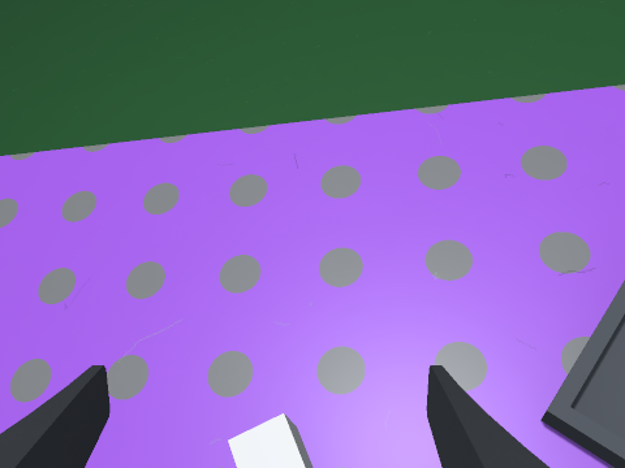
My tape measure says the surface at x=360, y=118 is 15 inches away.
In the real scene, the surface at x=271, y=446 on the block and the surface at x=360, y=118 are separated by 8.6 inches, point to point.
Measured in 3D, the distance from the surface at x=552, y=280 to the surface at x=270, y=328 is 6 inches.
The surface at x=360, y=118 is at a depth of 15 inches.
